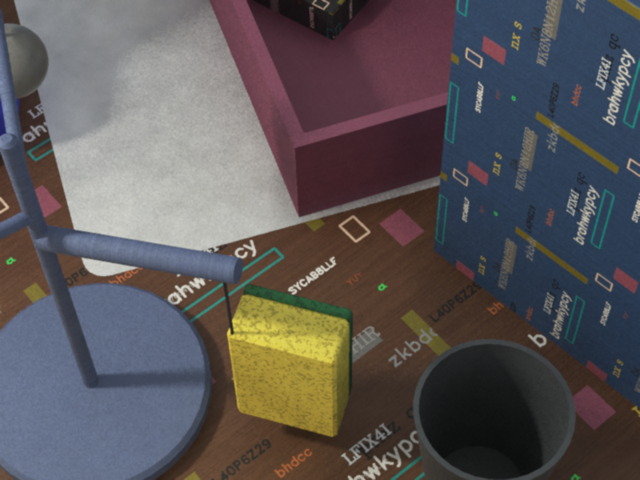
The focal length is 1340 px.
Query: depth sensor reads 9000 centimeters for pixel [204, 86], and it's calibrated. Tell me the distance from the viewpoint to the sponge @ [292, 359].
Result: 70.2 centimeters
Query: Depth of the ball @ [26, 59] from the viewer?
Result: 69.9 centimeters
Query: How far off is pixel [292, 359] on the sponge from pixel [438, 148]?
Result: 23 centimeters
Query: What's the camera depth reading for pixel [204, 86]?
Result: Roughly 94.9 centimeters. The 9000 centimeters figure must have the wrong number or unit.
